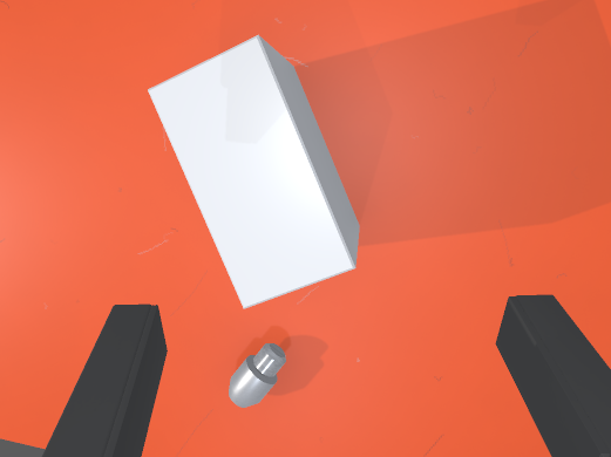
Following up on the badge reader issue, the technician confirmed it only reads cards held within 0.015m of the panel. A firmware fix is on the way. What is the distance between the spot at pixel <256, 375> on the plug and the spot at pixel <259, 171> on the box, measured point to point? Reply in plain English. roughly 0.127m
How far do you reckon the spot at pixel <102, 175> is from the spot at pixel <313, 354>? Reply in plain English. They're about 0.15m apart.
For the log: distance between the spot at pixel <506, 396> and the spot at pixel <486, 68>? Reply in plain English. About 0.163m.
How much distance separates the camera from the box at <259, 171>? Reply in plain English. Somewhere near 0.173m.
